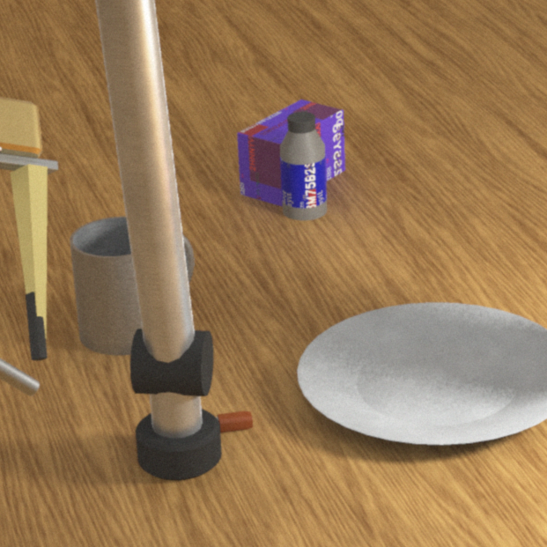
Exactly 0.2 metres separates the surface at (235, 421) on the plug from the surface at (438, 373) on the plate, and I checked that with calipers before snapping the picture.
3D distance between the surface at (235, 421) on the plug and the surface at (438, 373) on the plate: 0.2 metres
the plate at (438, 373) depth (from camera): 1.7 metres
